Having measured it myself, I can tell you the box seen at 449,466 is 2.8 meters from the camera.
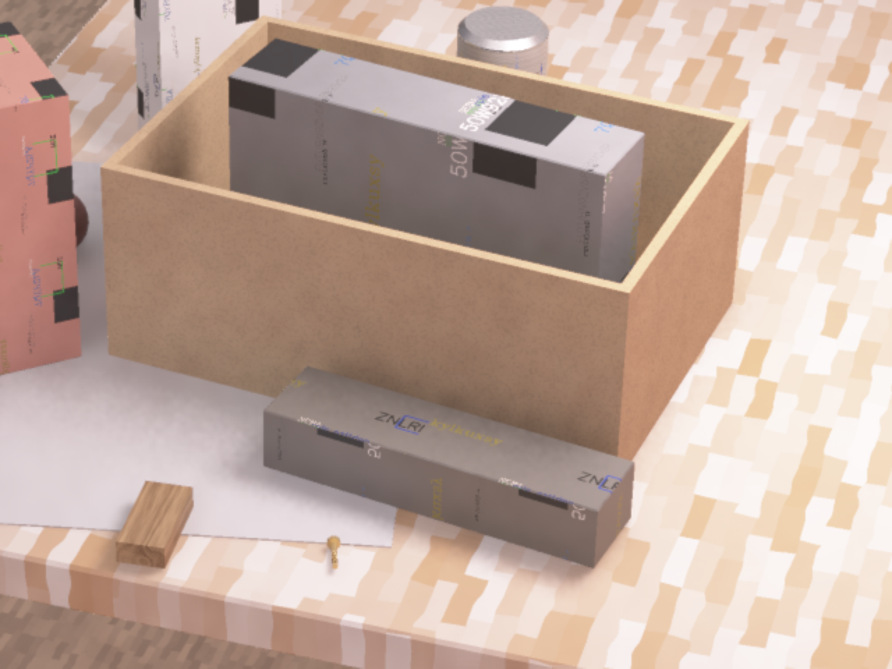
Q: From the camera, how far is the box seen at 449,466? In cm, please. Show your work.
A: Distance from the camera ≈ 280.0 cm (as stated)
No estimate is needed, so the answer is 280.0 cm.
